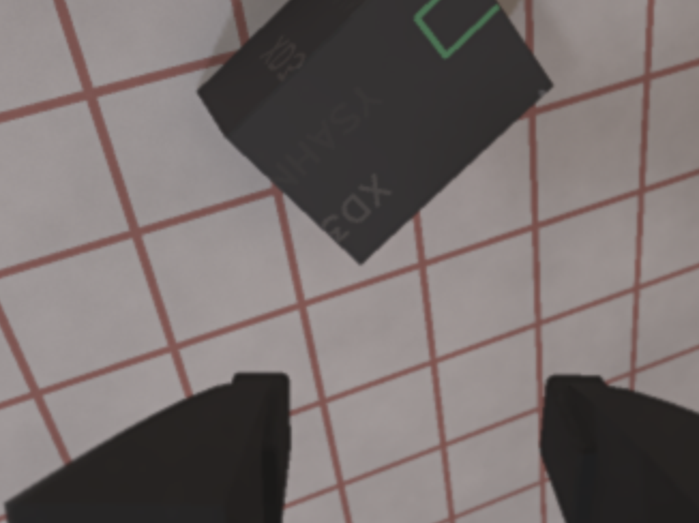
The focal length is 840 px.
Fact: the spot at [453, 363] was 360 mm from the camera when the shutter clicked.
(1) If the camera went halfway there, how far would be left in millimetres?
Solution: 180 mm.
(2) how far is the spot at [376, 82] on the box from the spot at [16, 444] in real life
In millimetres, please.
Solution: 185 mm.
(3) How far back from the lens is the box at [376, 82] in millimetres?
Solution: 237 mm.
